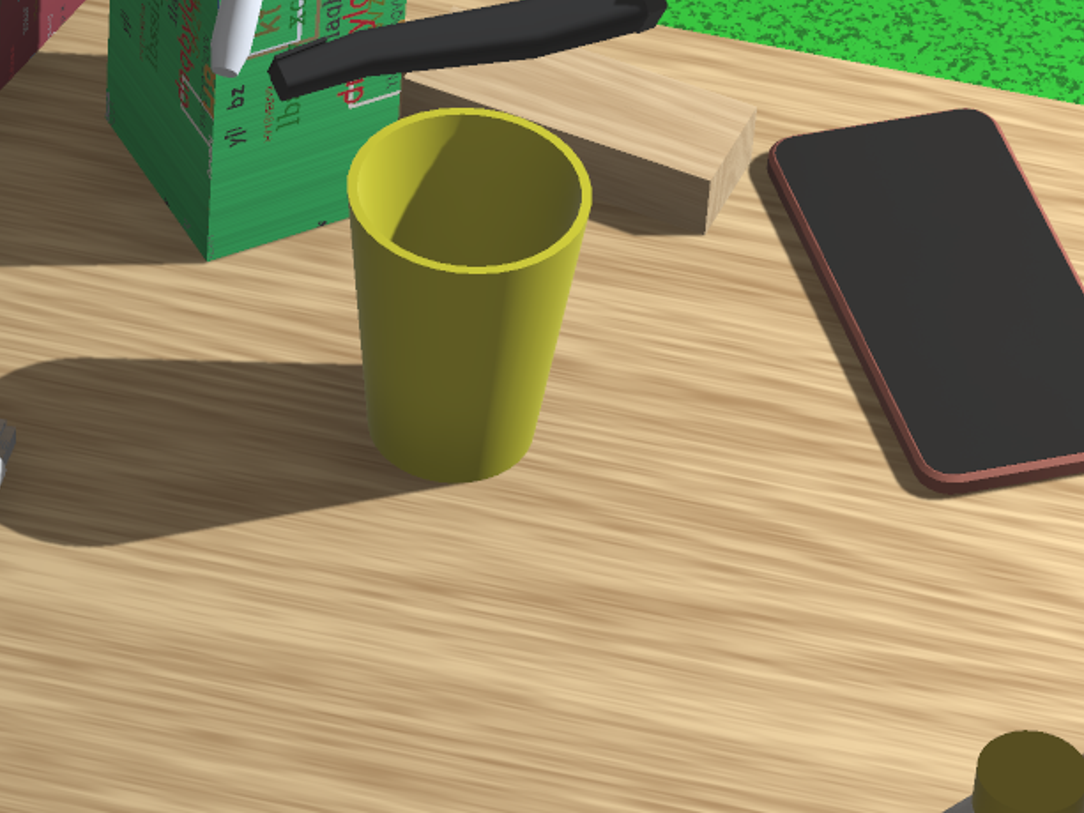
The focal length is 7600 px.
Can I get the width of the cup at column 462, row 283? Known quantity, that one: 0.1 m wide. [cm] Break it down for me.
True size ≈ 10.0 cm (your figure)
No estimate is needed, so the answer is 10.0 cm.
